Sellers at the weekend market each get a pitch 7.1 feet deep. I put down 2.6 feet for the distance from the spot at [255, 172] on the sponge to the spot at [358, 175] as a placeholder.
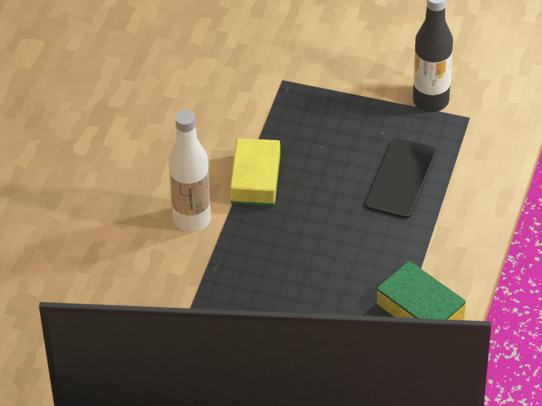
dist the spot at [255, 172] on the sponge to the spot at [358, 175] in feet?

Roughly 0.6 feet.

